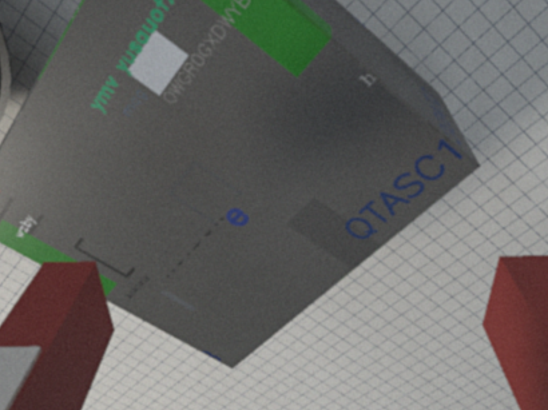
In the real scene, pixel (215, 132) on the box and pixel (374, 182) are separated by 1.9 inches, point to point.
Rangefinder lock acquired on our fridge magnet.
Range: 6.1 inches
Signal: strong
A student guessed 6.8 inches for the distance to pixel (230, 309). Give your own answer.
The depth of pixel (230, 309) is 6.9 inches.
